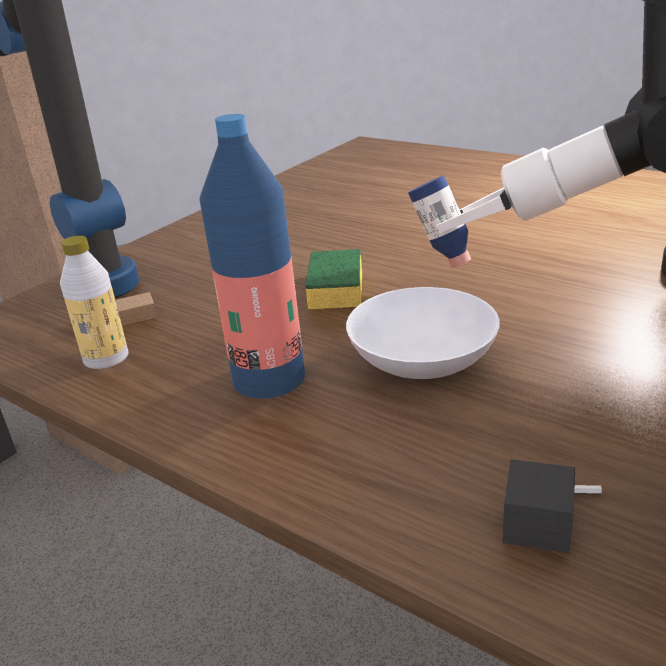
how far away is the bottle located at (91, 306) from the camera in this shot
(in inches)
About 35.3 inches
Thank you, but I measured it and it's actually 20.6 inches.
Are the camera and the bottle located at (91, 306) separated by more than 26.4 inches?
No
